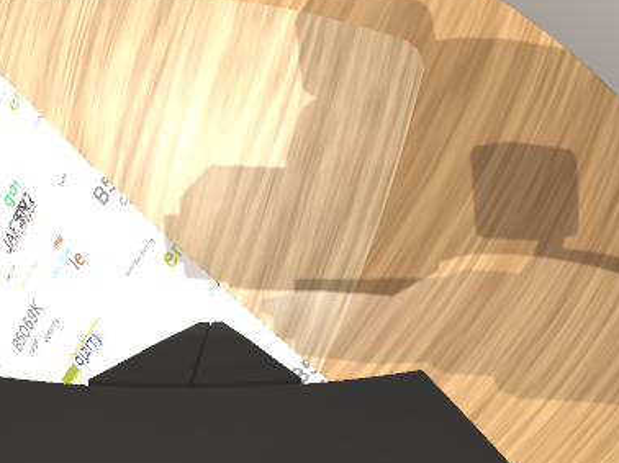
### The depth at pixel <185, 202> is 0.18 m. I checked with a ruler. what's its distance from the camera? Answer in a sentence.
No need to estimate: it's 0.18 m.

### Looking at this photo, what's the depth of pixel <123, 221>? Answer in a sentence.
The camera is 0.184 m from pixel <123, 221>.

